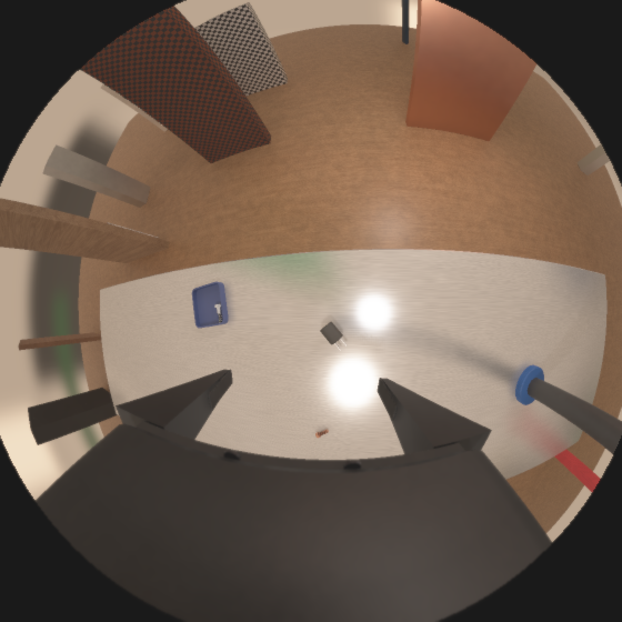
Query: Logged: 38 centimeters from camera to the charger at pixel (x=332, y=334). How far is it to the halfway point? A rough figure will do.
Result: 19 centimeters
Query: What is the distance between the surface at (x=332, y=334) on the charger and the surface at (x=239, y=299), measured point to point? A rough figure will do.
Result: ~23 centimeters
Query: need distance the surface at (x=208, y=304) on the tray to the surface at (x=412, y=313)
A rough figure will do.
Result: ~46 centimeters
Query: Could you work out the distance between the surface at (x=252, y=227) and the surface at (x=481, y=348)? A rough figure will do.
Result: ~139 centimeters
